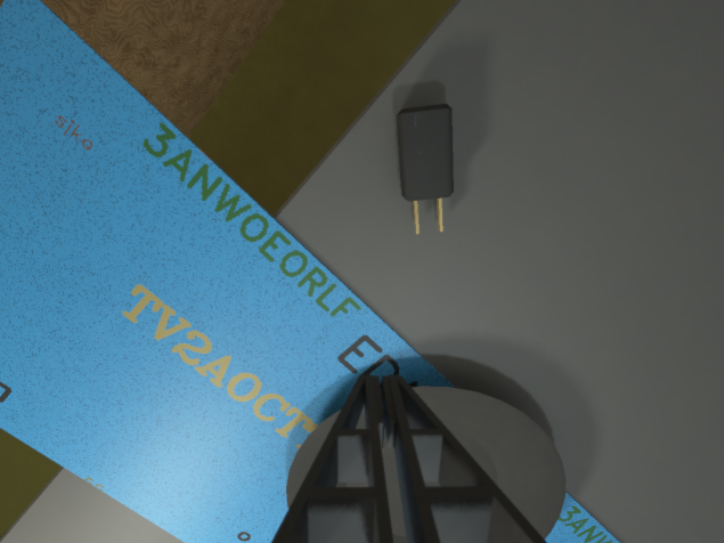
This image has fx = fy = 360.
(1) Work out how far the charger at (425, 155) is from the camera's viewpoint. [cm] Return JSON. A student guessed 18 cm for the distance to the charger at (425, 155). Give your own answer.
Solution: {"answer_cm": 17.8}
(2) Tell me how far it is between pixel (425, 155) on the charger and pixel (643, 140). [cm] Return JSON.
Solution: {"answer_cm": 11.7}
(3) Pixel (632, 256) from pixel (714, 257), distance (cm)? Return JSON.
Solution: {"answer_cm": 4.7}
